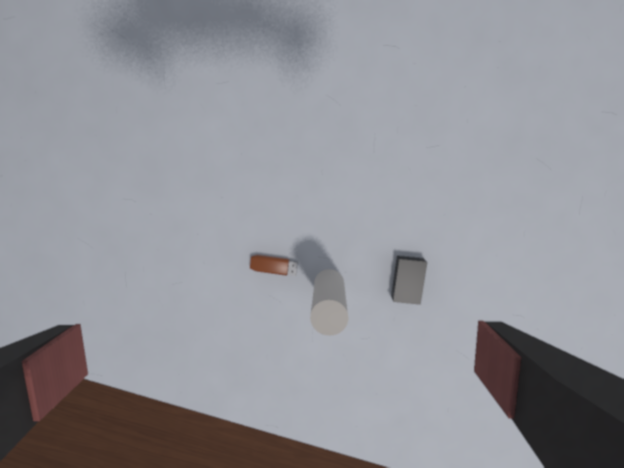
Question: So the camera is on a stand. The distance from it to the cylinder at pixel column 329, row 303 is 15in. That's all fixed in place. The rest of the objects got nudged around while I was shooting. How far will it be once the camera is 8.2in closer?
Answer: 6.8in

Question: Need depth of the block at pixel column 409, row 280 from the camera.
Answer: 18.3in

